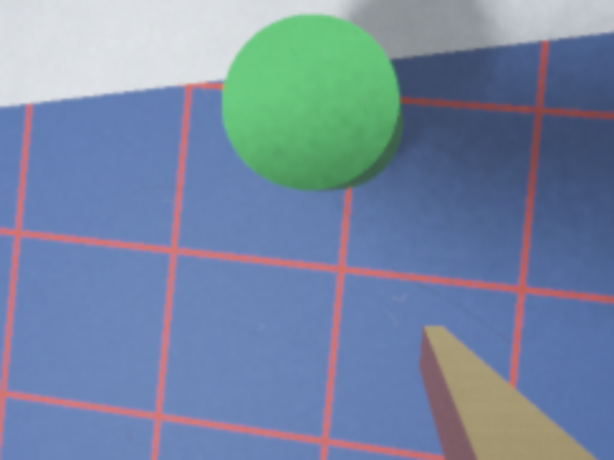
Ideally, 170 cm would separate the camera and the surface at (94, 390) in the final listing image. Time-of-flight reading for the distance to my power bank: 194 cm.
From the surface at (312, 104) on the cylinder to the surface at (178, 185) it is 10 cm.
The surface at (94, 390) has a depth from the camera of 32 cm.
